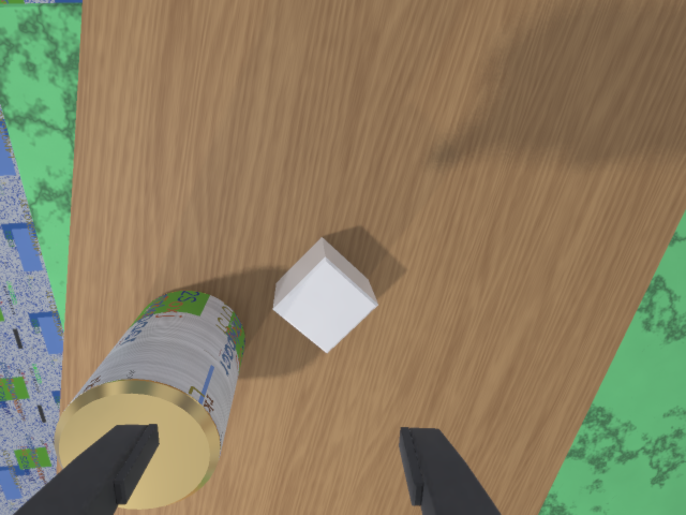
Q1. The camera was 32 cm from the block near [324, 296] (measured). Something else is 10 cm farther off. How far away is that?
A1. 42 cm

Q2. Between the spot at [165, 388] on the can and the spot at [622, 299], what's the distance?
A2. Around 40.8 cm

